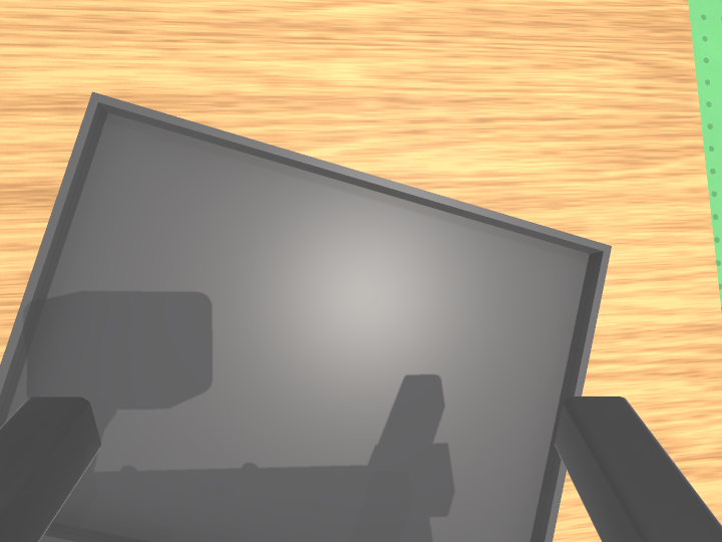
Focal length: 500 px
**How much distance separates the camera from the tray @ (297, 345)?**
18.7 centimeters

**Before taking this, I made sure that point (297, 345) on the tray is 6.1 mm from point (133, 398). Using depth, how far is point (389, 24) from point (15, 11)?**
14.2 centimeters

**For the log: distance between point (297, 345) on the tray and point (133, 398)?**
About 6.1 centimeters, going by the photo. Is 6.1 mm a typo?

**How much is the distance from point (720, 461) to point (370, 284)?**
16.7 centimeters

